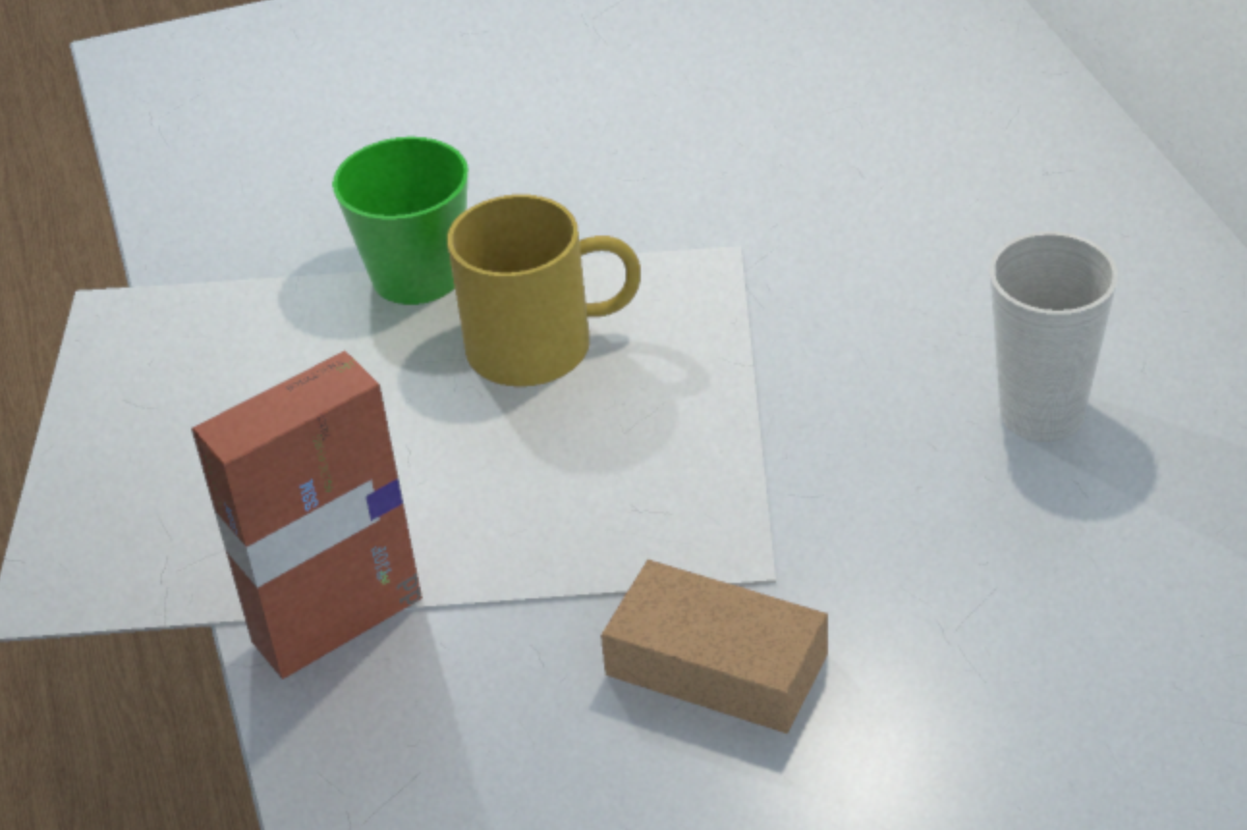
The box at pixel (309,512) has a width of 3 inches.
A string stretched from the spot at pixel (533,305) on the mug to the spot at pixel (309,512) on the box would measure 7.3 inches.
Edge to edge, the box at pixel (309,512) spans 3 inches.
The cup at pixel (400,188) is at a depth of 43.9 inches.
